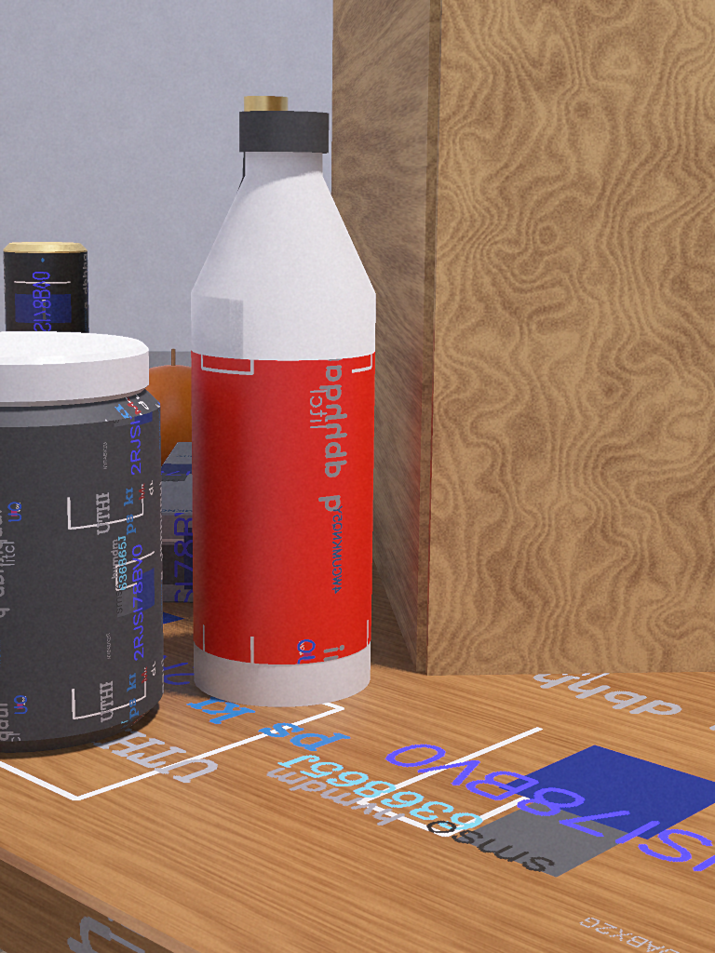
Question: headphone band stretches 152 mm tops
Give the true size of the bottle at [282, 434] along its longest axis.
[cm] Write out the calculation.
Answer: Distance from the camera ≈ 50.8 cm
Opposite edges: (283, 111), (283, 706)
Span in the image = 706 − 111 = 595 px
Focal length ≈ 1530 px
Real span = distance from the camera × span in the image / focal length = 50.8 × 595 / 1530 = 19.8 cm
